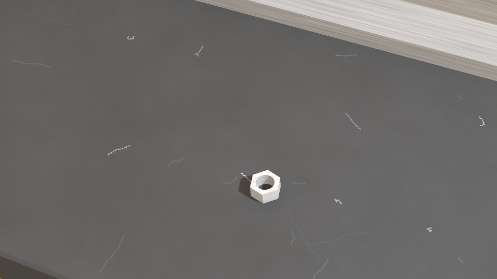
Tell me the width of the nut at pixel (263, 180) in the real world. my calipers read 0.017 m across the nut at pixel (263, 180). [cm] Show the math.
Physical size = 1.7 cm (given)
Answer: 1.7 cm
